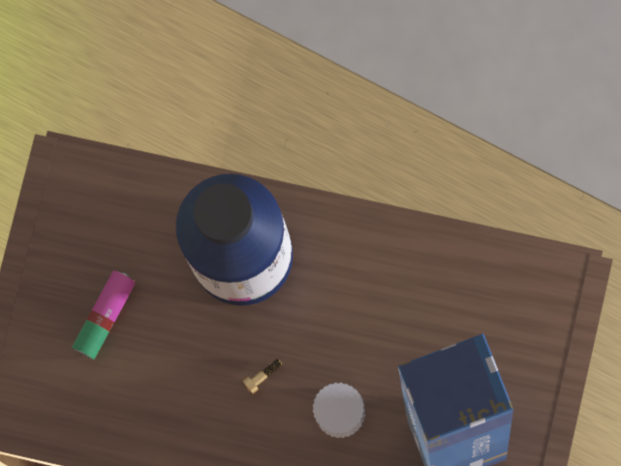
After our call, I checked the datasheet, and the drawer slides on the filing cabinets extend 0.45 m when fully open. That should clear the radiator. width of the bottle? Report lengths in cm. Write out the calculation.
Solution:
Depth ≈ 132.8 cm
Edge pixels: (188, 263), (282, 216)
Apparent size = √((282 − 188)² + (263 − 216)²) = 105 px
Focal length ≈ 2500 px
Real size = depth × apparent size ÷ focal length = 132.8 × 105 ÷ 2500 = 5.6 cm
